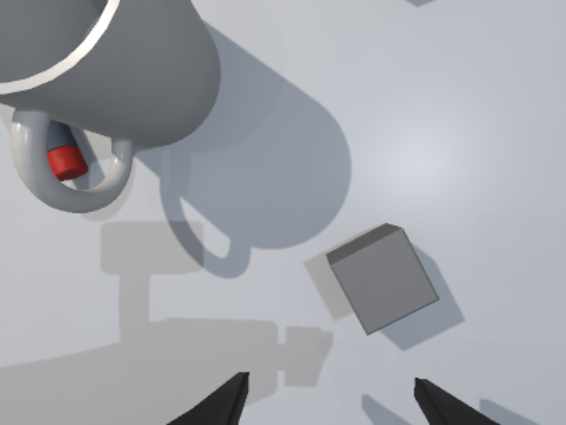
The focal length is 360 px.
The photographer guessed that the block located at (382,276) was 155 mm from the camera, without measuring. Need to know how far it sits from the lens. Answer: It's roughly 167 mm from the lens.
